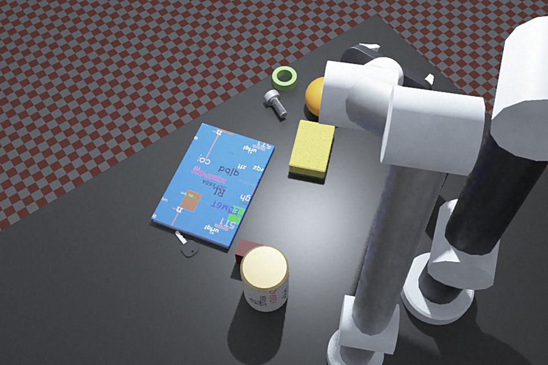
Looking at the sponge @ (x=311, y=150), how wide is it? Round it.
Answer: Close to 0.07 m.
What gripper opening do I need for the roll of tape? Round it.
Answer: Probably around 0.05 m.
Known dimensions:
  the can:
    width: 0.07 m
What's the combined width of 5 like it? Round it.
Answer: It works out to 0.35 m.
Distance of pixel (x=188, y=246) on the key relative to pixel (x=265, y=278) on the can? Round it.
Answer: 0.2 m
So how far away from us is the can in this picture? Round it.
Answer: That's 0.9 m.
